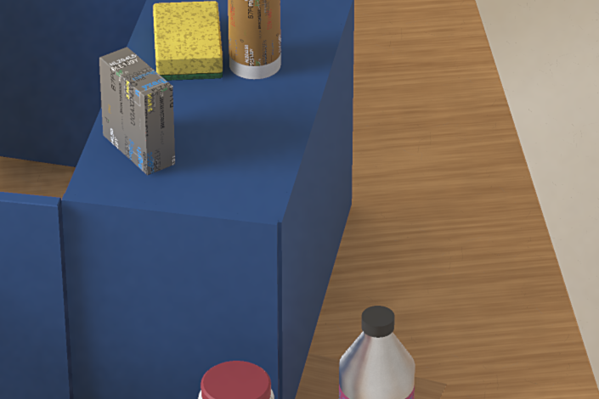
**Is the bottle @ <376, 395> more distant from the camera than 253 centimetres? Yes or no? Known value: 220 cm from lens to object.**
No.

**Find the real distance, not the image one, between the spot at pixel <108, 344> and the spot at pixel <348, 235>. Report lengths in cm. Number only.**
32

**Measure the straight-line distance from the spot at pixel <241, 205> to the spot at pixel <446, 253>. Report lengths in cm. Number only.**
35

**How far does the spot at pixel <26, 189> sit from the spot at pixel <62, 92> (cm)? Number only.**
9

